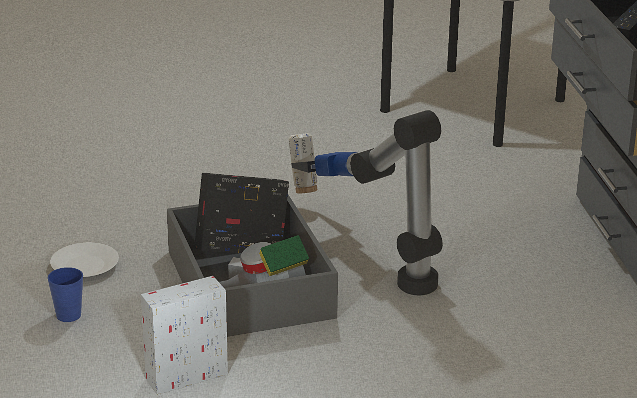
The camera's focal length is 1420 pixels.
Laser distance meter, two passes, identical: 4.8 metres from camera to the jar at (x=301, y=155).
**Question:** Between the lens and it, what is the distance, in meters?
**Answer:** 4.8

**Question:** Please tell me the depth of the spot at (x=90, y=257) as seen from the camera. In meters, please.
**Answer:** 4.6

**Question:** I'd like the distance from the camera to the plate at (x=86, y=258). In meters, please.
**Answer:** 4.6

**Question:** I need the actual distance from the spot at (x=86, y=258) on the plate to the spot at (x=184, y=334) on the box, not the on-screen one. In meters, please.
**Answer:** 0.81

